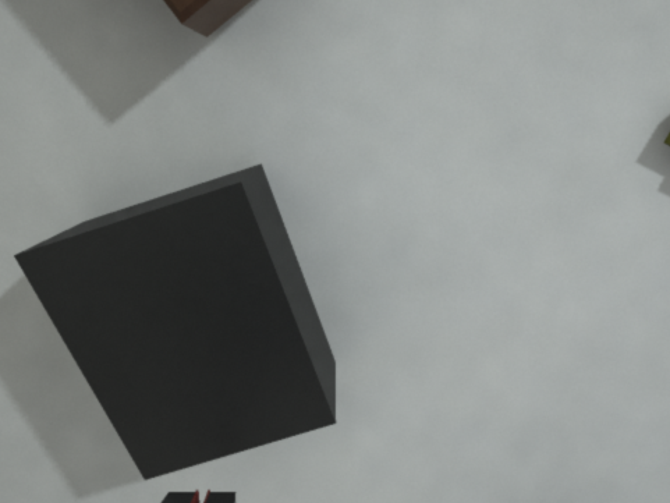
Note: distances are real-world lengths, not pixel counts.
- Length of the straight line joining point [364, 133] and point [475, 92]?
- ~34 millimeters
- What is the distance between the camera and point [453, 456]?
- ~178 millimeters
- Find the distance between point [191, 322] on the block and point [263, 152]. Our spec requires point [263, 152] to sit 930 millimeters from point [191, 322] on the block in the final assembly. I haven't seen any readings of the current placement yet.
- ~53 millimeters
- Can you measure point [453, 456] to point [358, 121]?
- ~123 millimeters
